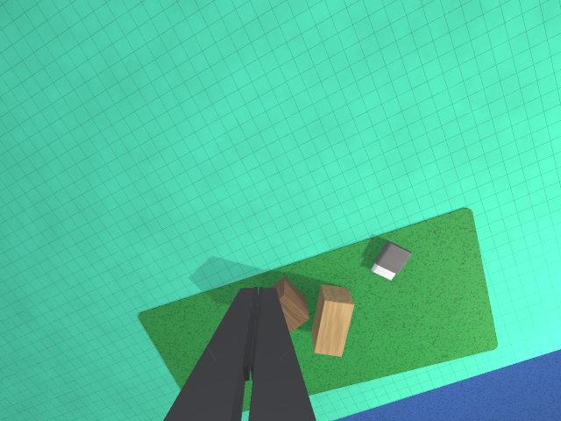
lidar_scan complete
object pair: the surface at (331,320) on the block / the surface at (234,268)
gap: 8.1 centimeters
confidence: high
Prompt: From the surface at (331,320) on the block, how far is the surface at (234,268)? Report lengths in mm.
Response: 81

